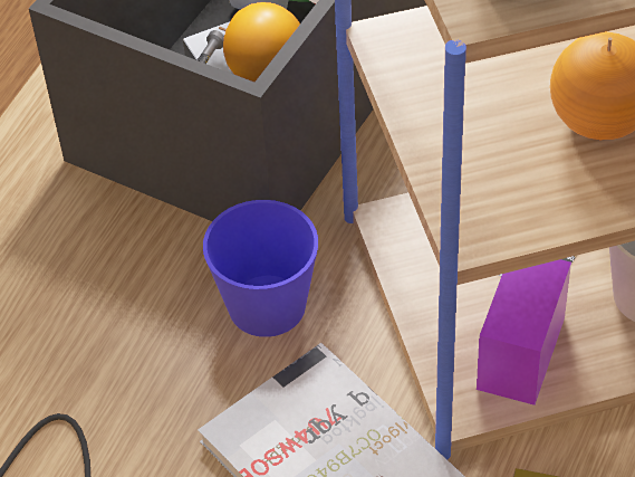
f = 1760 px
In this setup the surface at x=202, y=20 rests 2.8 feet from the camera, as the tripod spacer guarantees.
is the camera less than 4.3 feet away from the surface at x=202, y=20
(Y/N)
Y
